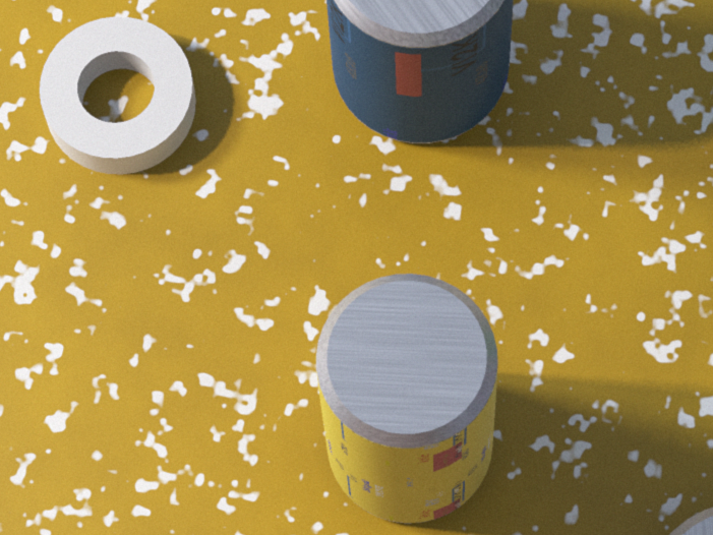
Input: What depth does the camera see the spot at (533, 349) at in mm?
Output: 1180
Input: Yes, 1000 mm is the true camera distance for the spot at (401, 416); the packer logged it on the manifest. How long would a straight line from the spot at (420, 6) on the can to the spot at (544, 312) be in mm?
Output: 143
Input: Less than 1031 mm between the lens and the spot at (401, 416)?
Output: Yes.
